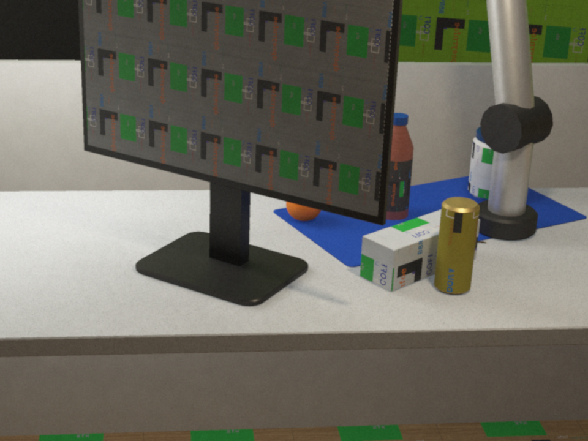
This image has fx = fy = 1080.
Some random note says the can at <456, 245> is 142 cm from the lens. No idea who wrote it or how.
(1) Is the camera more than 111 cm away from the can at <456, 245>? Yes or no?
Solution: Yes.
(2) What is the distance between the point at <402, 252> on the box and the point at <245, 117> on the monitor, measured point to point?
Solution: 30 cm.
